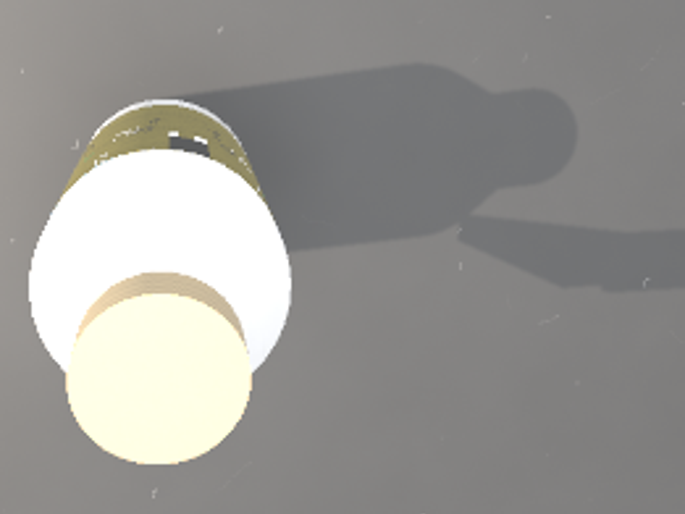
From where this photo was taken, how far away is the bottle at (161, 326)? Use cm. Approx. 16 cm.
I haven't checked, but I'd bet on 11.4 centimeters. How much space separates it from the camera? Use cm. Approx. 16 cm.
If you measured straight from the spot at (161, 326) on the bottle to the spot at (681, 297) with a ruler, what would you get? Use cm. Approx. 25.2 cm.
